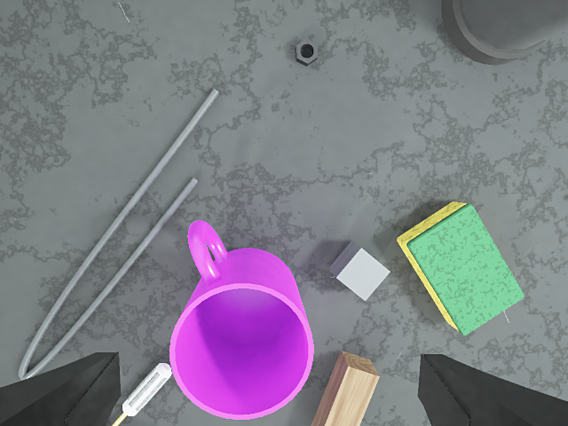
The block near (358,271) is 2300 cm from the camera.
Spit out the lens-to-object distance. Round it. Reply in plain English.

About 29 cm, going by the photo. Is 2300 cm a typo?

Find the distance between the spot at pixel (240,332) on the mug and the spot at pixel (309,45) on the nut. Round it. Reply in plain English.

~23 cm

